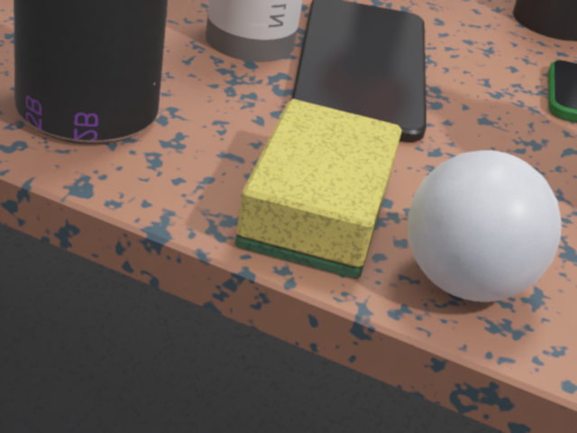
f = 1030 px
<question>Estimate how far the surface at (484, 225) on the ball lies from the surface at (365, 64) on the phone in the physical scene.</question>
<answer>22 cm</answer>
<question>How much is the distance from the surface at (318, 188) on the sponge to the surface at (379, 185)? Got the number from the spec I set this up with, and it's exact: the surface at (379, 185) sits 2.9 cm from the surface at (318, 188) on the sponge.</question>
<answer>2.9 cm</answer>
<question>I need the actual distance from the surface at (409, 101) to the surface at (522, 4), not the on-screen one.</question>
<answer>17.5 cm</answer>
